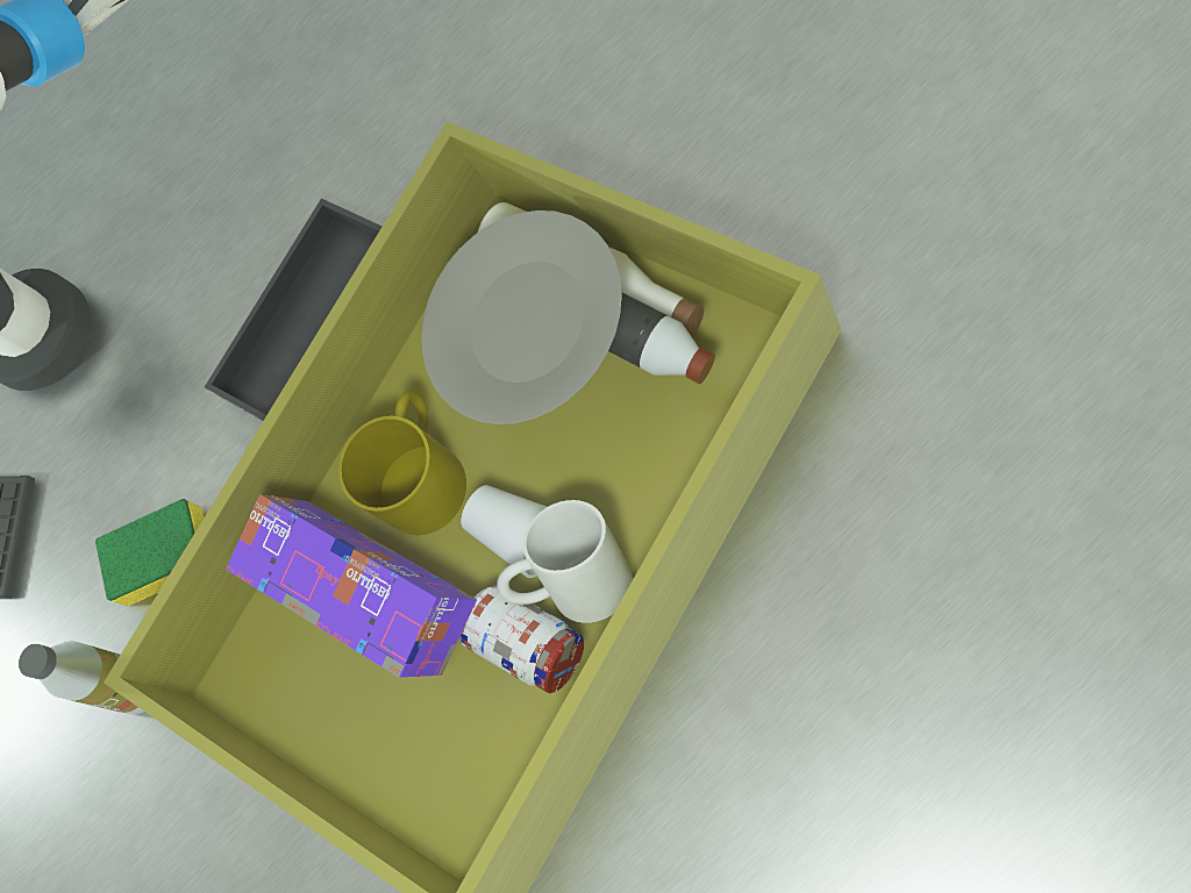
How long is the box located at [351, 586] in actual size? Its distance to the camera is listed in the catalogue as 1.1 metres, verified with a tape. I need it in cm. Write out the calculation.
Depth ≈ 110.0 cm (given)
Edges: (245, 526), (454, 648)
Size in the image = √((454 − 245)² + (648 − 526)²) = 242 px
Focal length ≈ 1450 px
Physical size = depth × size in the image / focal length = 110.0 × 242 / 1450 = 18.4 cm
